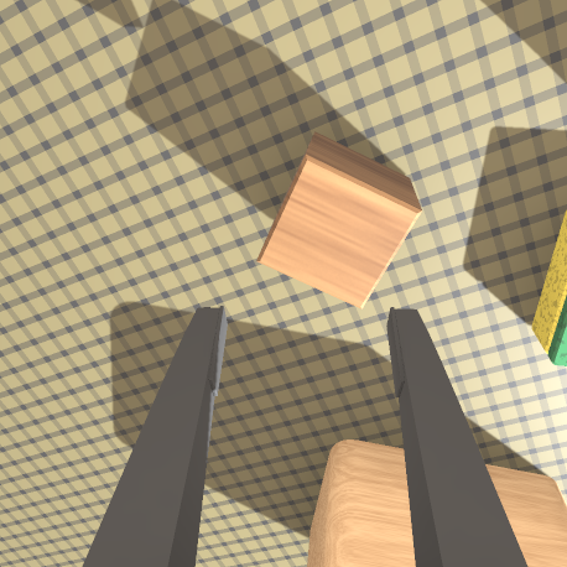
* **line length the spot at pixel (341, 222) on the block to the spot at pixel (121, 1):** 11.4 cm
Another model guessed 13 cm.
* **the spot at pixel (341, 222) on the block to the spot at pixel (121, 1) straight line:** 11.4 cm
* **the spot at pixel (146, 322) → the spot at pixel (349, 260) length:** 12 cm
